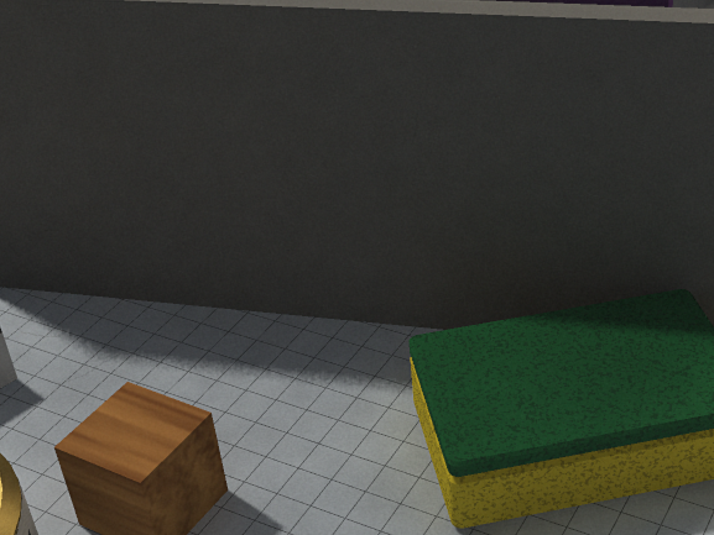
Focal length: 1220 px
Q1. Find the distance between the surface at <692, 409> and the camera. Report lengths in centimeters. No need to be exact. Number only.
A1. 35

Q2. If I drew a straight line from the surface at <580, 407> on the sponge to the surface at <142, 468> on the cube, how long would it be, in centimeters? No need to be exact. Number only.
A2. 13

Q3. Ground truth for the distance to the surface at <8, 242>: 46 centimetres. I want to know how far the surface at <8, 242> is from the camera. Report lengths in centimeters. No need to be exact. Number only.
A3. 46

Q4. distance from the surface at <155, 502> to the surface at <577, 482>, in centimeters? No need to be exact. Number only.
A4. 12

